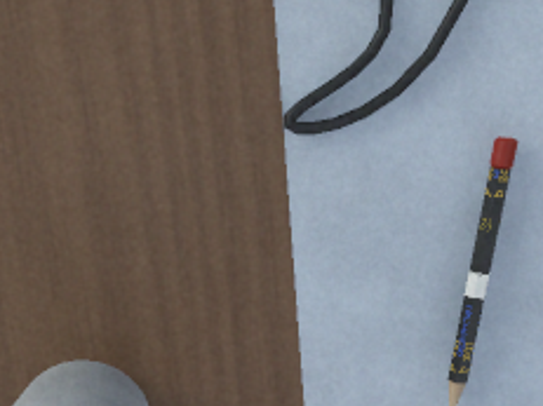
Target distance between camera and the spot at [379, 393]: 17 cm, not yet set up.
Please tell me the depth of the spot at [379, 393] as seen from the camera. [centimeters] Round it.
28
